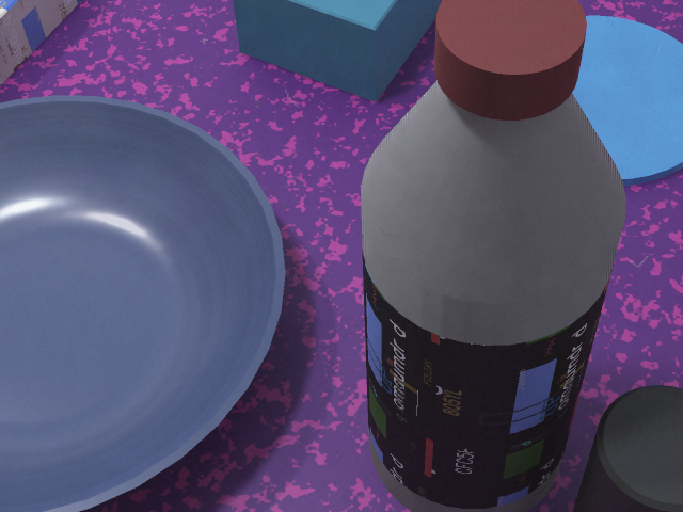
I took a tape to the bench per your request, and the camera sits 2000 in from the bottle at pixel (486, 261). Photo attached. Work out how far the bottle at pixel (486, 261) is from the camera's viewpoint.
That 2000 in doesn't fit this picture. I'd estimate 10.1 in.
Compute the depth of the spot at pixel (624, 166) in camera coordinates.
Around 17.3 in.
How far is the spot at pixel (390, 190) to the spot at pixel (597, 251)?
About 1.9 in, straight-line.
